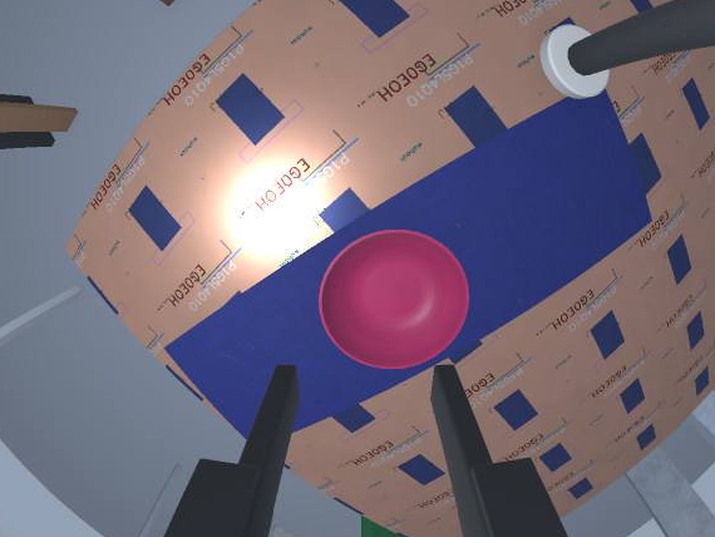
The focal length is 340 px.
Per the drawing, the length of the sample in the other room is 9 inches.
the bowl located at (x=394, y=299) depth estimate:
15 inches.
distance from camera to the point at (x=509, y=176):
13 inches.
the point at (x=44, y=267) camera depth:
53 inches.
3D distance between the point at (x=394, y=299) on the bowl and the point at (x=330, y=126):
8 inches.
